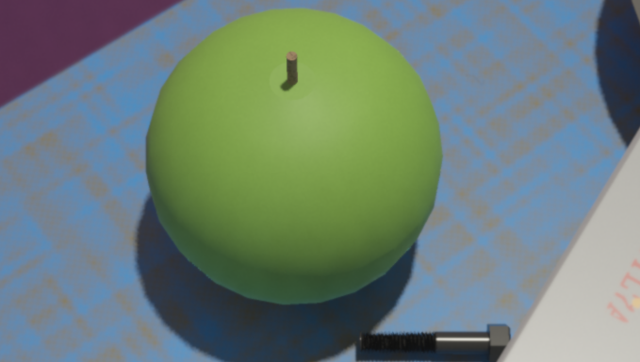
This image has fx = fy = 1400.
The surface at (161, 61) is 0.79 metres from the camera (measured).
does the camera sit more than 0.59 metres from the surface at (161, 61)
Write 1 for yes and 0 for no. 1
